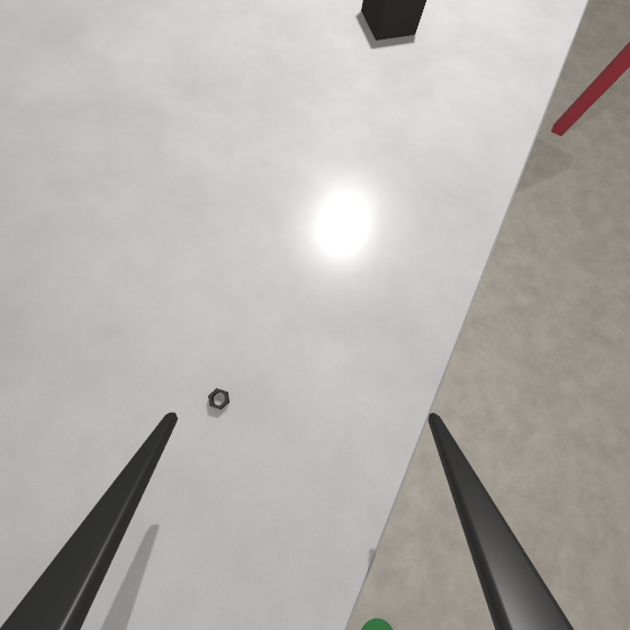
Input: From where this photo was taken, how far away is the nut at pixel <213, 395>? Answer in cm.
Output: 17.3 cm
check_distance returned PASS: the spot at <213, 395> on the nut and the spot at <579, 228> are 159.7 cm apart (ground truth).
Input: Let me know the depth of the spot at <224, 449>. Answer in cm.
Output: 18.3 cm
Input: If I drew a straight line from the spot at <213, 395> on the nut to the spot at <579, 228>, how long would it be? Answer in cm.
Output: 159.7 cm
